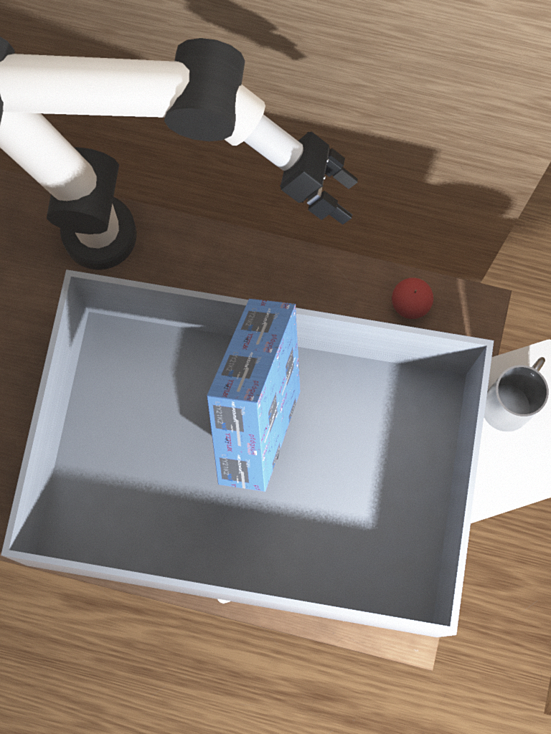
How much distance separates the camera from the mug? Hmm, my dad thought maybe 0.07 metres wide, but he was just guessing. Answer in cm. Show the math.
Real size ≈ 7.5 cm
Edge pixels: (501, 375), (537, 412)
Size in pixels = √((537 - 501)² + (412 - 375)²) = 52 px
Focal length ≈ 1150 px
Distance from the camera = focal length · real size / size in pixels = 1150 · 7.5 / 52 = 165.9 cm
